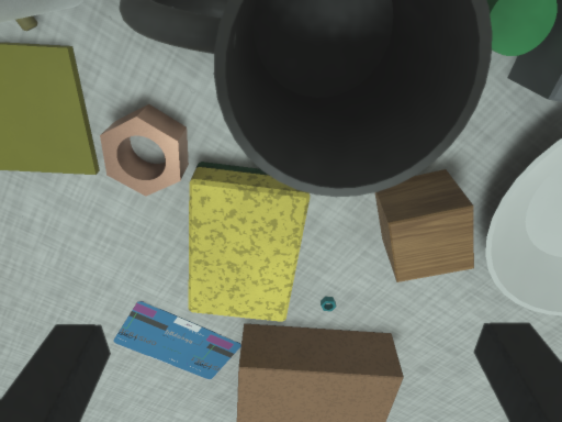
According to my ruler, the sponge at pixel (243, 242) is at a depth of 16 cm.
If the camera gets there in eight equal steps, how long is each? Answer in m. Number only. 0.02
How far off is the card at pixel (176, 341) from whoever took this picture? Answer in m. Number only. 0.218
